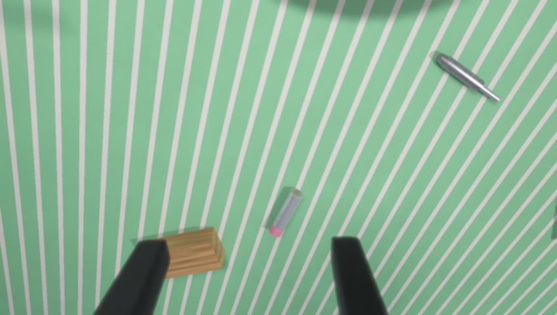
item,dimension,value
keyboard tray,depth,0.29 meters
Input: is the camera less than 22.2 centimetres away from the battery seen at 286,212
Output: no
